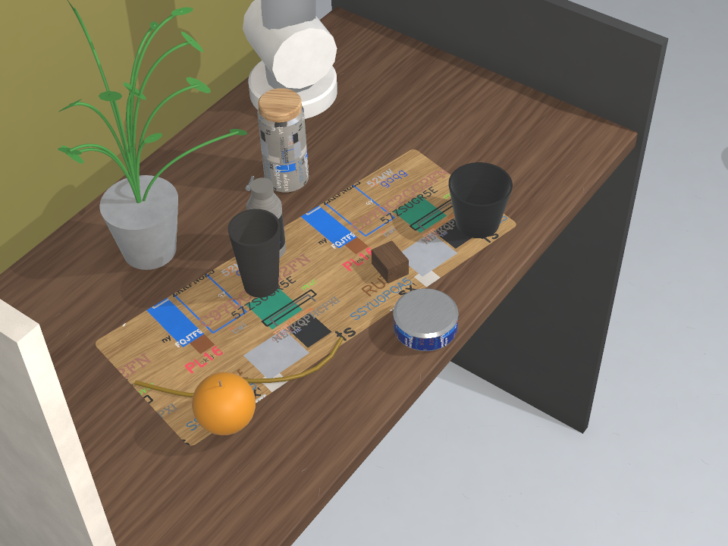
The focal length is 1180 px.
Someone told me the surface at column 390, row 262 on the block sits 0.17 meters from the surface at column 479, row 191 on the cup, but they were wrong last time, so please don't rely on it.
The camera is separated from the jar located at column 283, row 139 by 1.66 meters.
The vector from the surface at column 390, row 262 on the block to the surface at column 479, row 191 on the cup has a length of 0.19 meters.
